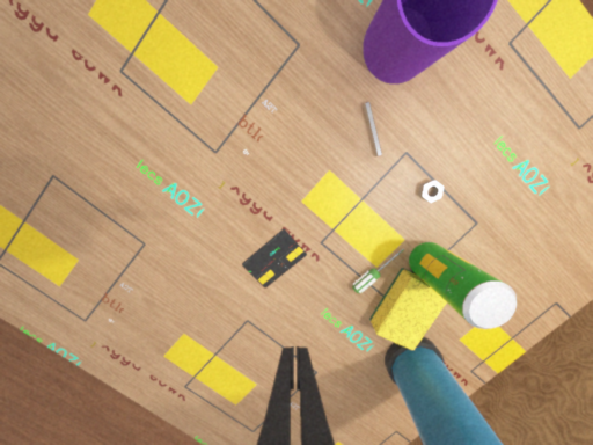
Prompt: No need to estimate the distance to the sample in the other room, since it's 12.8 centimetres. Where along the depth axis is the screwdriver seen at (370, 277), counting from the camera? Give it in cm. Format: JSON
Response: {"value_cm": 36.8}

